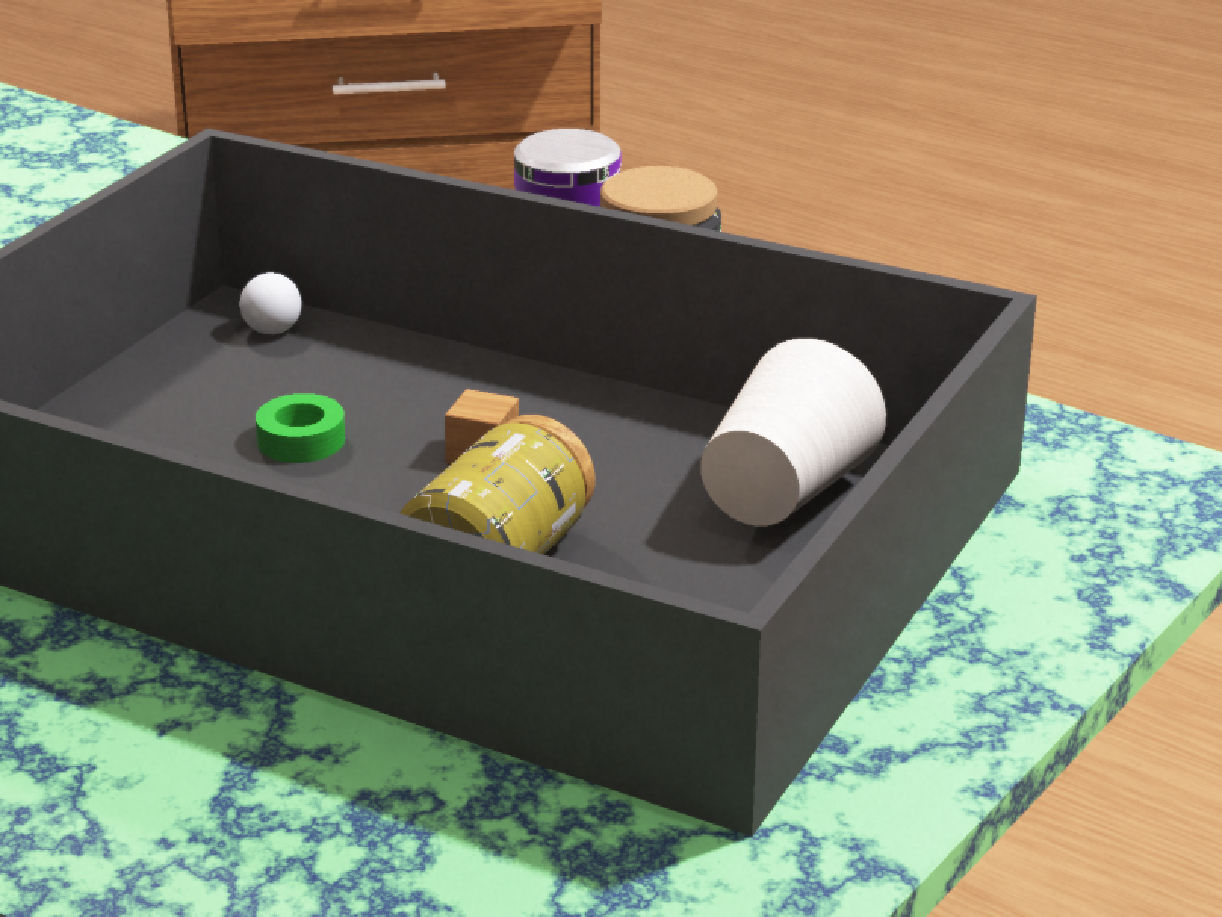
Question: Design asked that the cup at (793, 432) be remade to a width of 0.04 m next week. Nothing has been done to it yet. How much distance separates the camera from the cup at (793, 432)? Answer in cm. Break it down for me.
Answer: True size ≈ 7.5 cm
Opposite edges: (743, 388), (835, 480)
Apparent size = √((835 − 743)² + (480 − 388)²) = 130 px
Focal length ≈ 2370 px
Depth = focal length × true size ÷ apparent size = 2370 × 7.5 ÷ 130 = 136.7 cm
